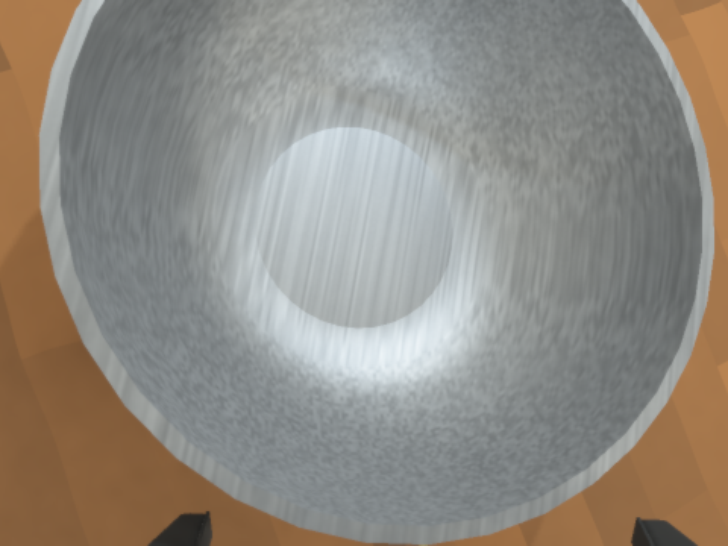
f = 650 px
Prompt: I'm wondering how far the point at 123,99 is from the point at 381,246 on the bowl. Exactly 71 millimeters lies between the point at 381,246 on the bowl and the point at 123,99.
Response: 71 millimeters

